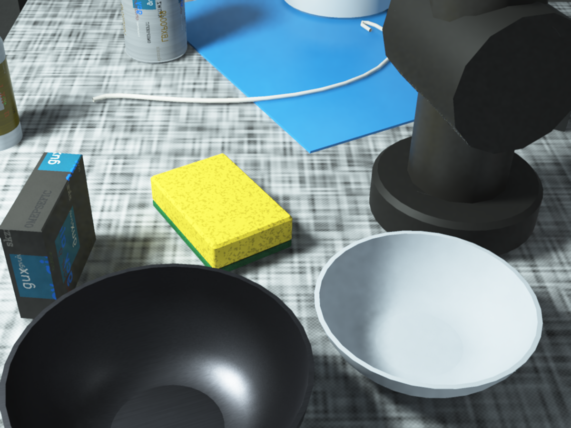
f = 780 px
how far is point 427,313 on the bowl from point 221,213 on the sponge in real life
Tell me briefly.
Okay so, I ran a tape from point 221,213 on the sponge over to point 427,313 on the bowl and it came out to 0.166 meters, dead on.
From what you told me, 0.166 meters.
